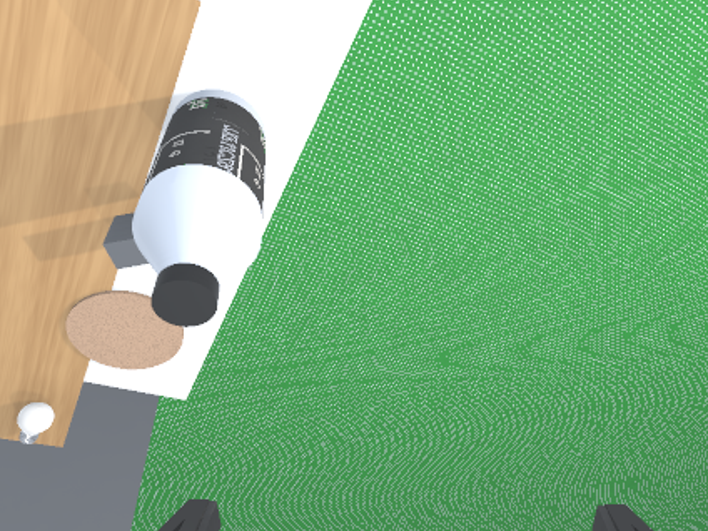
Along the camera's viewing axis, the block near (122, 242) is 40.5 cm out.
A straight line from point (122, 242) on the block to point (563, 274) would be 158.4 cm long.
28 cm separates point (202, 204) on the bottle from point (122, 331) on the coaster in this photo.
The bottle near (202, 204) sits 27.3 cm from the camera.
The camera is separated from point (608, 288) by 176.4 cm.
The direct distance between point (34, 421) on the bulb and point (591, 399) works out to 215 cm.
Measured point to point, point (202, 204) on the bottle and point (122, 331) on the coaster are 28 cm apart.
